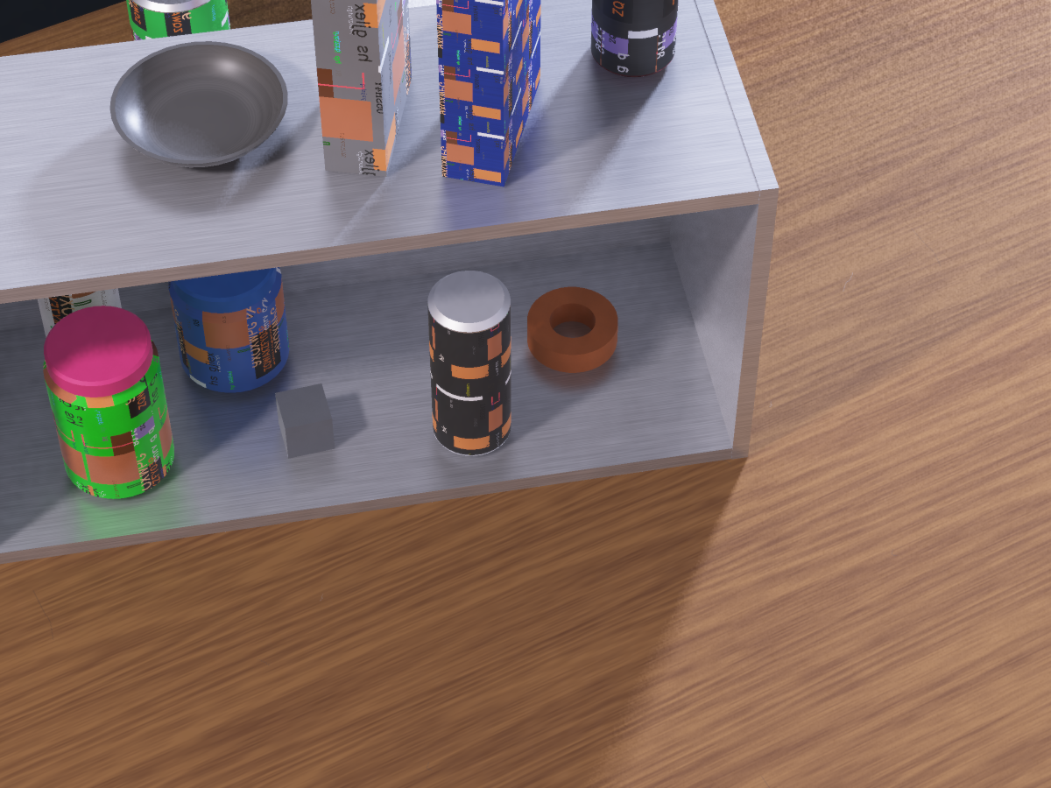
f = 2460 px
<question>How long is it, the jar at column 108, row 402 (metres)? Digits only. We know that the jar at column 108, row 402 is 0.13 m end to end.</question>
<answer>0.13</answer>
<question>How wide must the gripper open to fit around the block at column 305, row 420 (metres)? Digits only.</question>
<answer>0.03</answer>
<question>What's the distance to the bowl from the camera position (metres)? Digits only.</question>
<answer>1.49</answer>
